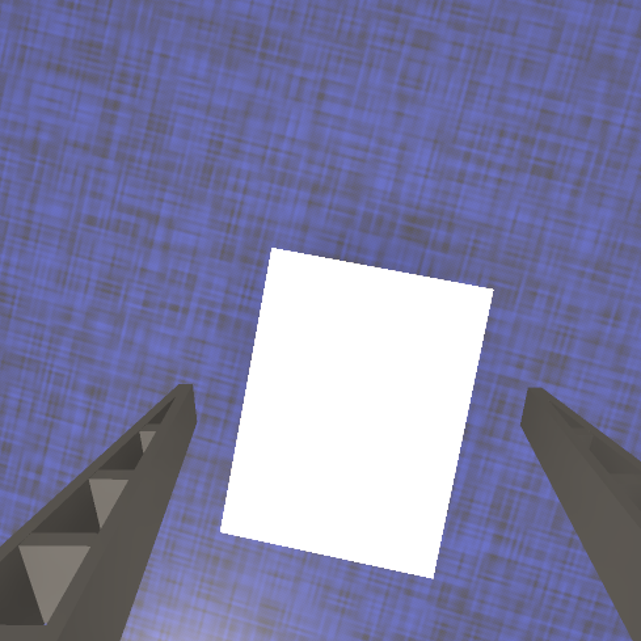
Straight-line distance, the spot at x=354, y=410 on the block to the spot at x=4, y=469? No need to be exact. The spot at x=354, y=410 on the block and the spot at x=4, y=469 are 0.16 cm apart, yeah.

Roughly 0.16 meters. The 0.16 cm figure must have the wrong number or unit.

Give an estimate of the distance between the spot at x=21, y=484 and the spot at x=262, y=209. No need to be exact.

0.15 meters

